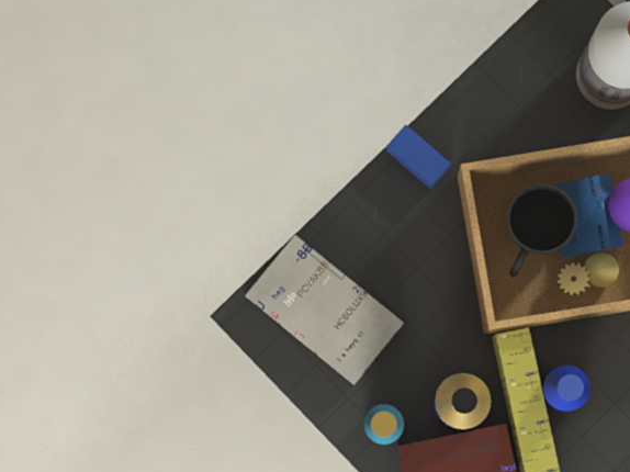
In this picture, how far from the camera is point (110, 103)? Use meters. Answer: Around 3.19 m.
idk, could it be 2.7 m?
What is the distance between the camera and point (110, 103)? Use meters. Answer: Around 3.19 m.
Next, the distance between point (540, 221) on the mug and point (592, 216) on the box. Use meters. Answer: Around 0.06 m.
